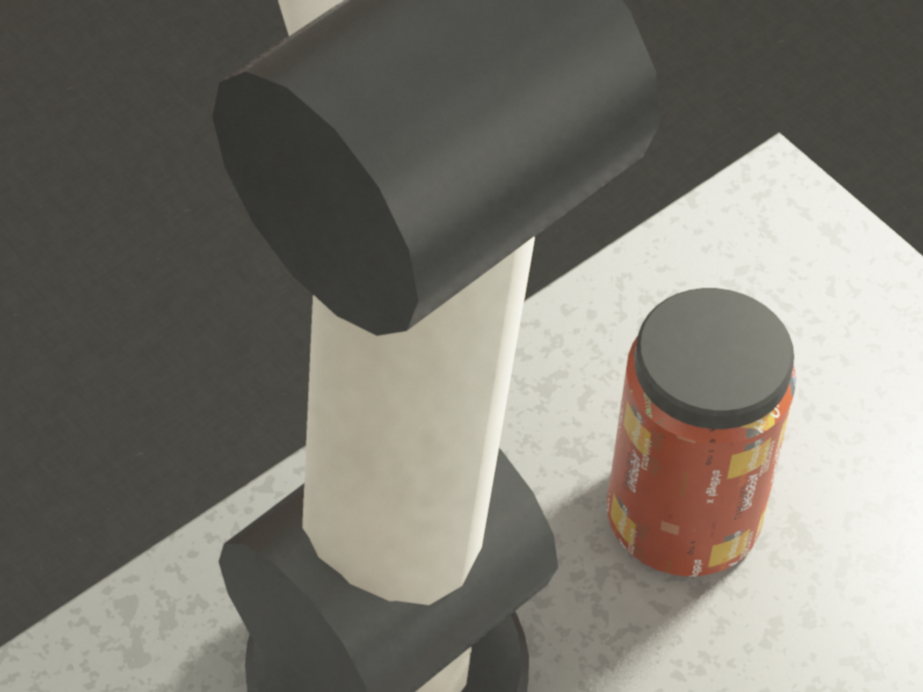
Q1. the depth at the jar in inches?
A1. about 46.8 in

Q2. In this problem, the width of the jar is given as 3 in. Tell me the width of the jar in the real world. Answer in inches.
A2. 3 in

